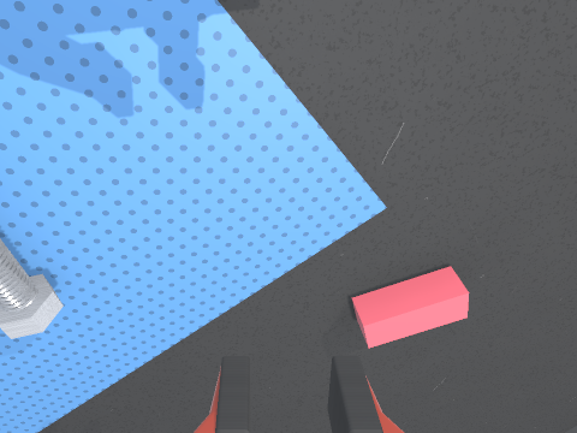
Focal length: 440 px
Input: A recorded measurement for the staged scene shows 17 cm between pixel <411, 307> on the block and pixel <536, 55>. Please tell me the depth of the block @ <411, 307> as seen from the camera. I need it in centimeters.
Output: 31.2
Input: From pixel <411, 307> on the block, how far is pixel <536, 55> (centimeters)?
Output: 17
